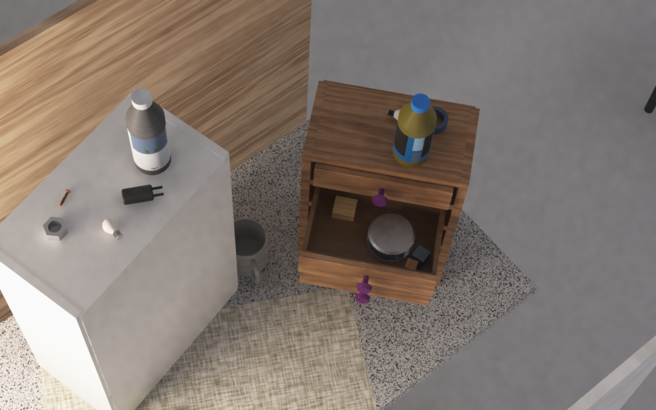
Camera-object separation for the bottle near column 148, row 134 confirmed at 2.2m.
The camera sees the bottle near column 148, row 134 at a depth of 2.2m.
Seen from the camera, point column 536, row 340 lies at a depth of 4m.
